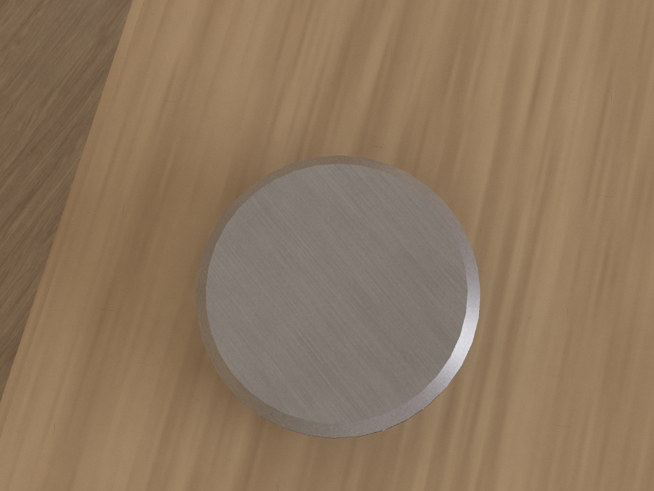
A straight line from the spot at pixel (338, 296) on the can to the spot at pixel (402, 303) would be 1.9 centimeters long.
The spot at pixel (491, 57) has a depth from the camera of 29 centimeters.
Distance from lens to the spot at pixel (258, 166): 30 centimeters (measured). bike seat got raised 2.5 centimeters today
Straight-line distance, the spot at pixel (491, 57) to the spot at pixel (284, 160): 8.5 centimeters.
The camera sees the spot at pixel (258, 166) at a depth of 30 centimeters.
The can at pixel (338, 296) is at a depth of 25 centimeters.
